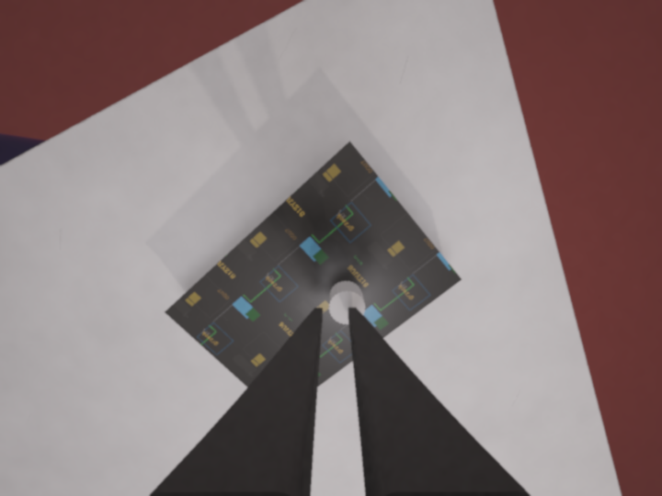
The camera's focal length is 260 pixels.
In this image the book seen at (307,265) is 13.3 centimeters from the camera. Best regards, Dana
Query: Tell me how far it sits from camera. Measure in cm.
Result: The camera is 13.3 centimeters from the book seen at (307,265).
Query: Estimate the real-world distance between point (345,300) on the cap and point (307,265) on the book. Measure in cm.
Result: It comes to 2.6 centimeters.
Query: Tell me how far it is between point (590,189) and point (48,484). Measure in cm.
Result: It comes to 121.8 centimeters.
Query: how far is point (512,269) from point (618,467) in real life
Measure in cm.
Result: I get 160.7 centimeters.
